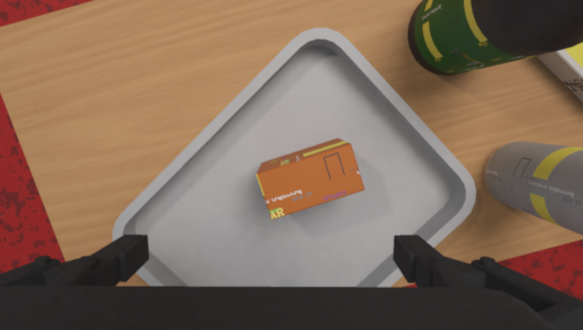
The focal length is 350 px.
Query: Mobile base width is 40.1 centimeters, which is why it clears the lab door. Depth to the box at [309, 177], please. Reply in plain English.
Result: About 22.7 centimeters from the camera.
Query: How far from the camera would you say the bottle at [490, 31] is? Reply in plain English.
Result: The depth is 17.9 centimeters.
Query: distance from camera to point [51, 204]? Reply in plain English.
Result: 28.9 centimeters from the camera.
